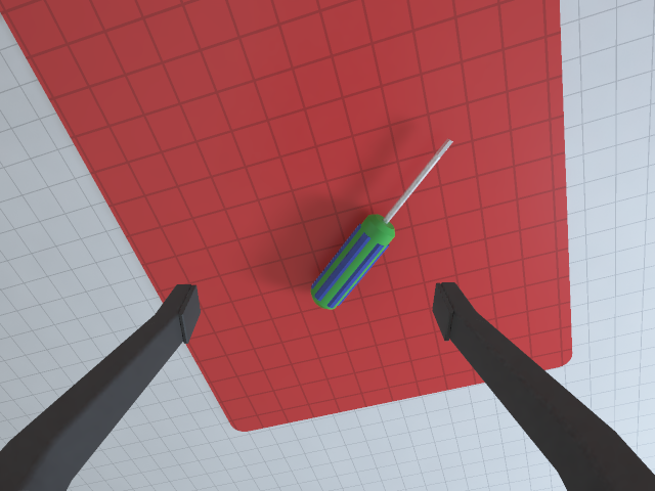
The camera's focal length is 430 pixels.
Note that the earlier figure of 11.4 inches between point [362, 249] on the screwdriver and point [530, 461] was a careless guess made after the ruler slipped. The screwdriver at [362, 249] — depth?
Roughly 9.6 inches.
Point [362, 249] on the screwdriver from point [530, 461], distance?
Roughly 10.2 inches.
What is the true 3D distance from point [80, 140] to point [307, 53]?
Roughly 5.2 inches.
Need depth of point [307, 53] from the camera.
Roughly 8.5 inches.
